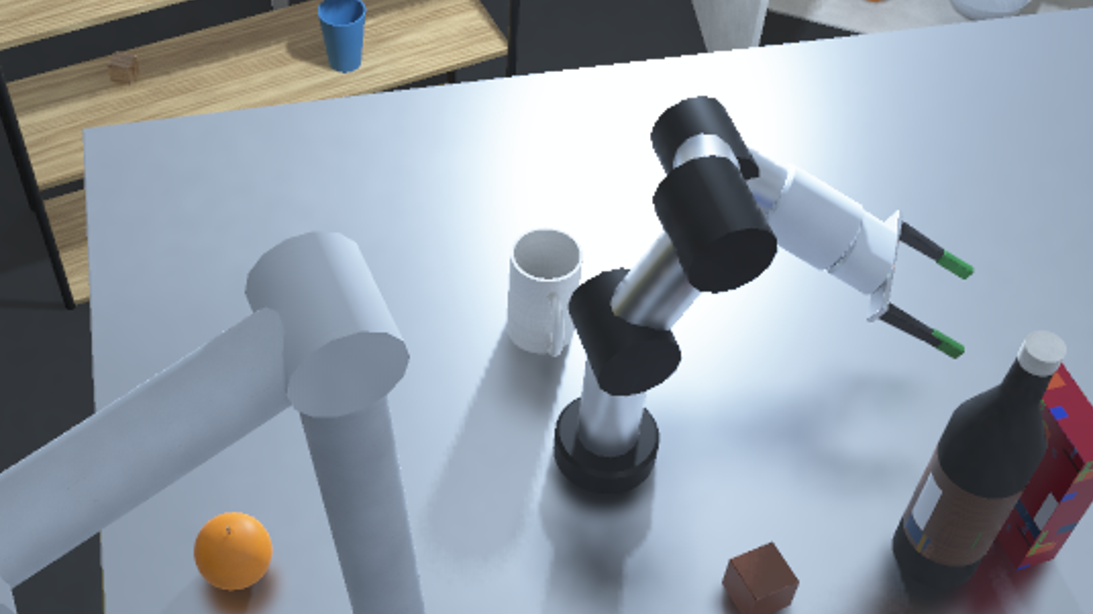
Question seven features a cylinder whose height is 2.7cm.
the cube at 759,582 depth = 124cm
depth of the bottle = 115cm
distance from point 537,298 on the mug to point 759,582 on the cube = 34cm
